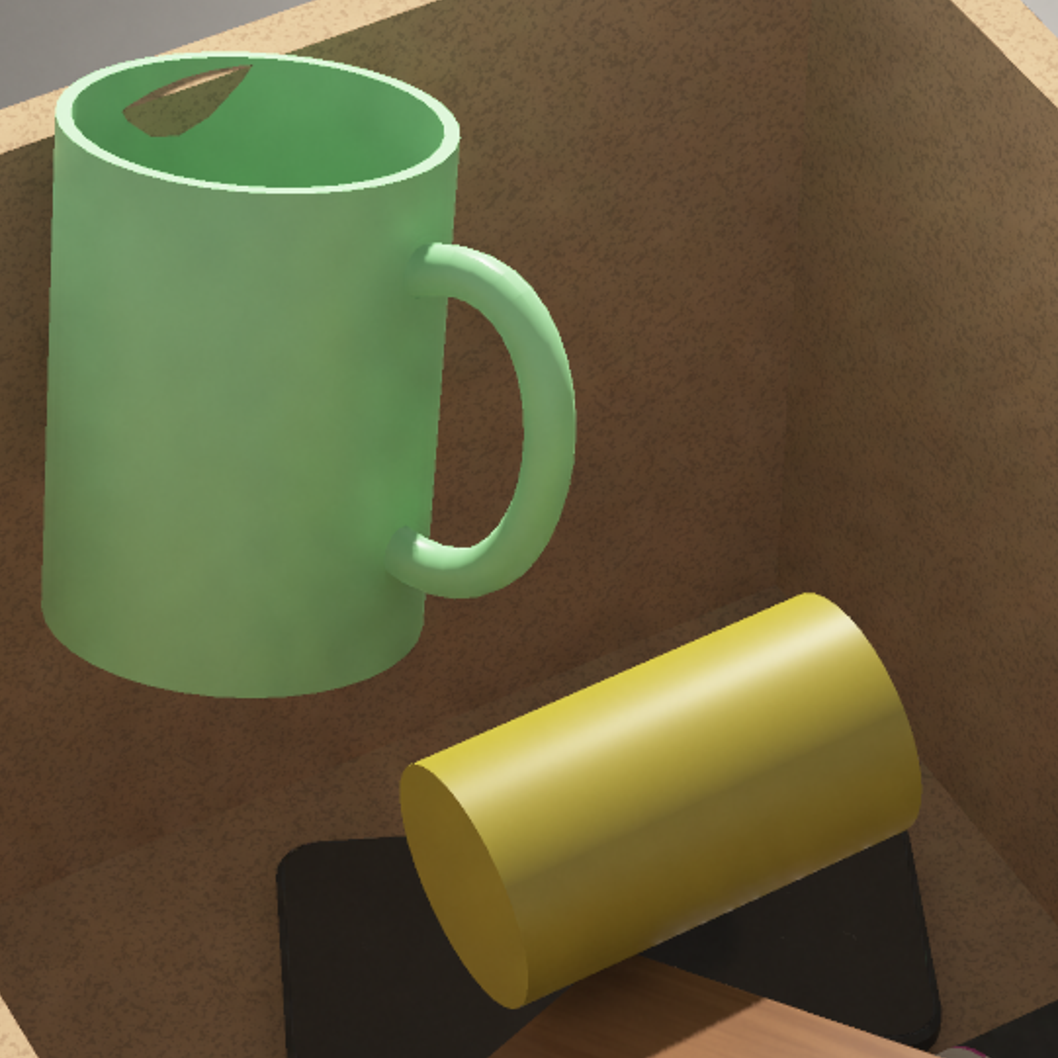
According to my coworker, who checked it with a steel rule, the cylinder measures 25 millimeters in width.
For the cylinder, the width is 25 millimeters.
